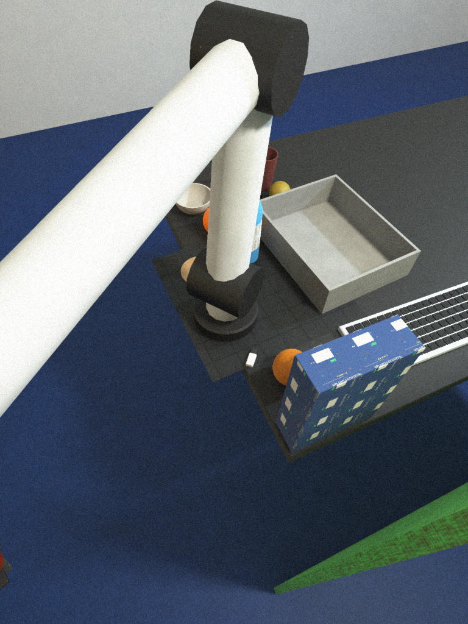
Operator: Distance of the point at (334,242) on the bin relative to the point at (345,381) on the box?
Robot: 564 mm
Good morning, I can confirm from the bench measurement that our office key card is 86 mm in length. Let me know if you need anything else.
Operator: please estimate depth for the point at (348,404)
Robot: 603 mm
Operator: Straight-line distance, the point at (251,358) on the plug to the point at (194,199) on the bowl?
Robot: 505 mm
